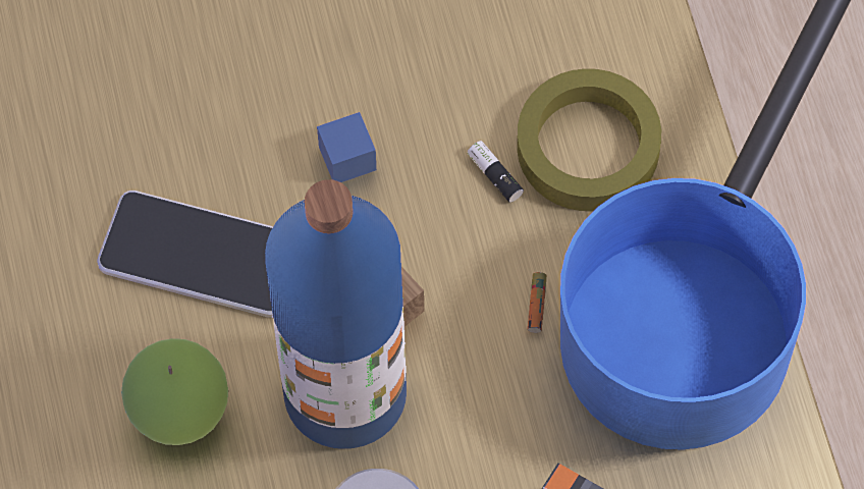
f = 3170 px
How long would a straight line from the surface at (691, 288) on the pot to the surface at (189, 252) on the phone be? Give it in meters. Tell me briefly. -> About 0.37m, straight-line.
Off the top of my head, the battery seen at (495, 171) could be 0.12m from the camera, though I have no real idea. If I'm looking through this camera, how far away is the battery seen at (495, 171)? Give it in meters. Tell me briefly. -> Roughly 2.32m.
